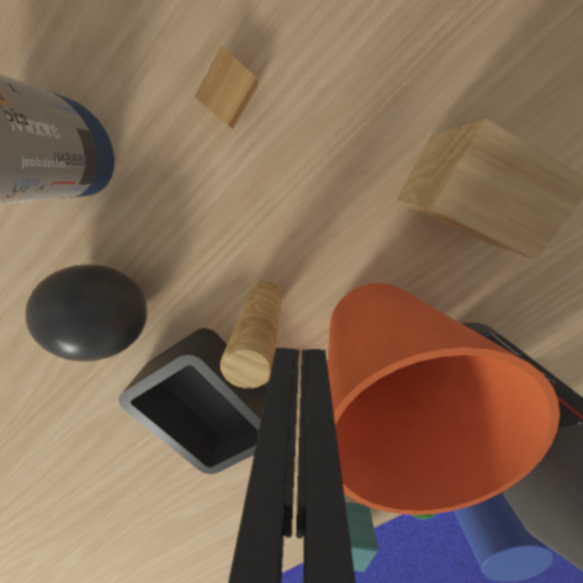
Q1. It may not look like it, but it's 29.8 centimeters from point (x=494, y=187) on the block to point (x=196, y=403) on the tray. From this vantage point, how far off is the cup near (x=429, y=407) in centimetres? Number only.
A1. 19.9

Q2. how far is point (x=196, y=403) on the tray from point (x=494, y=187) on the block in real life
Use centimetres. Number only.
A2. 29.8

